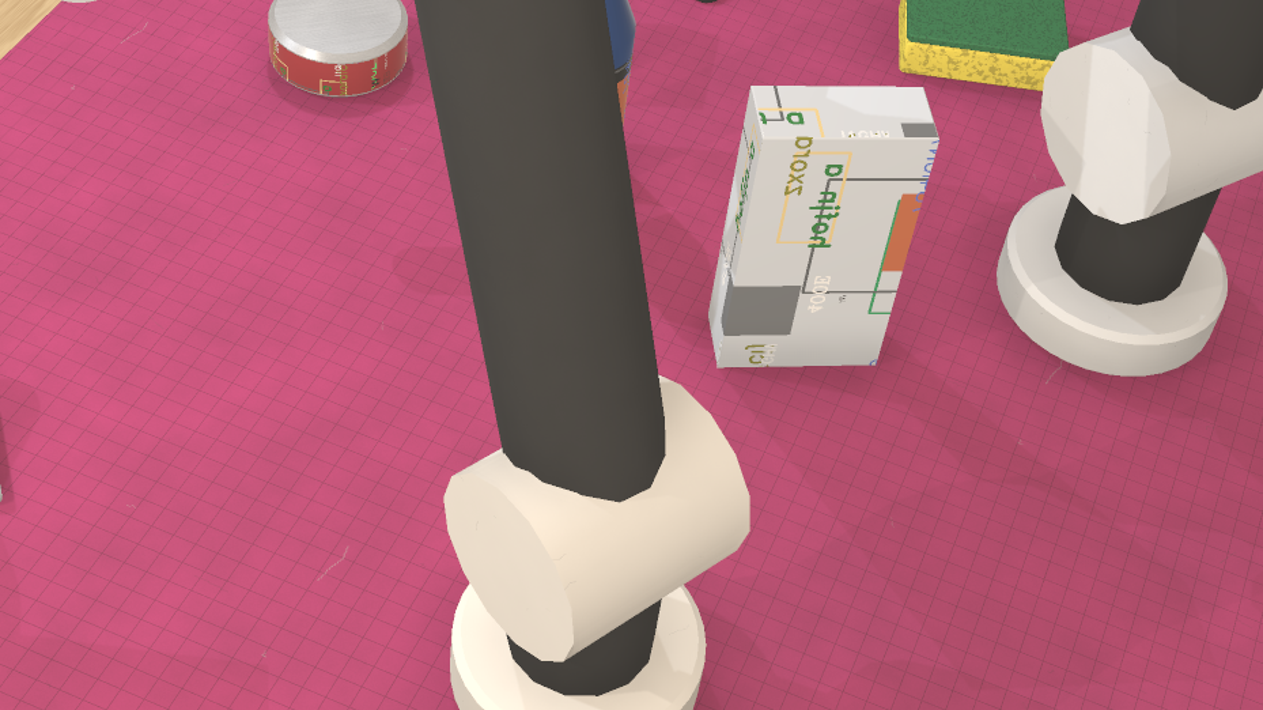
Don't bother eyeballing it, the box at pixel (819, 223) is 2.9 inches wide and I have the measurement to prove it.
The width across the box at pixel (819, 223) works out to 2.9 inches.
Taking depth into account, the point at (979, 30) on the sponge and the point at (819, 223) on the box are 9.4 inches apart.
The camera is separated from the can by 36.7 inches.
